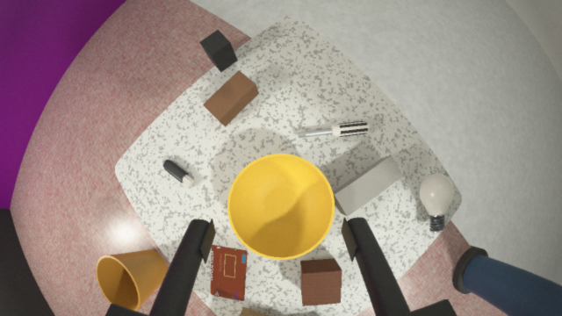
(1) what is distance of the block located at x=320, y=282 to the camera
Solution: 22.9 centimeters
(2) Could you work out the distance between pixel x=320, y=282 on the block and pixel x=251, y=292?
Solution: 11.4 centimeters
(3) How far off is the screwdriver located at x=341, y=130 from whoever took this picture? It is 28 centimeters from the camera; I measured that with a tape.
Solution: 28 centimeters
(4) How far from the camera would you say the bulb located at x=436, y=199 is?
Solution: 23.2 centimeters
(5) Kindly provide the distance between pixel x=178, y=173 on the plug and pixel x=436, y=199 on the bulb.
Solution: 35.9 centimeters
